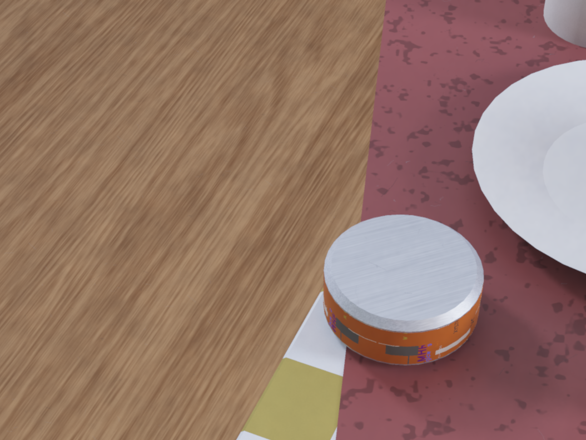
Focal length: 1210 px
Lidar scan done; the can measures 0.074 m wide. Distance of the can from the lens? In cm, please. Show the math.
Physical size = 7.4 cm (given)
Edges: (323, 288), (481, 291)
Size in the image = sqrt((481 - 323)^2 + (291 - 288)^2) = 158 px
Depth = focal length * physical size / size in the image = 1210 * 7.4 / 158 = 56.7 cm
